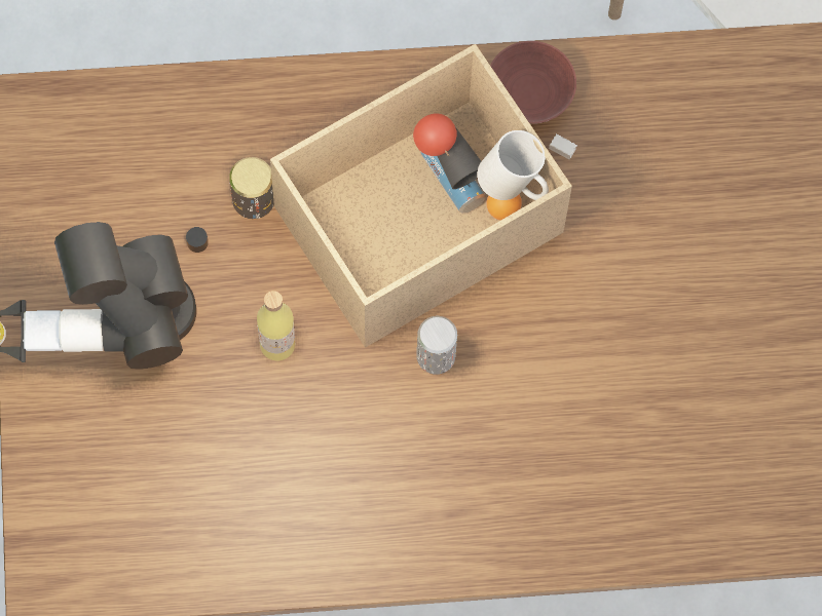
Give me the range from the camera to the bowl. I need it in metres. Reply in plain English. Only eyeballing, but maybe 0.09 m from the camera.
The bowl is at a depth of 4.98 m.
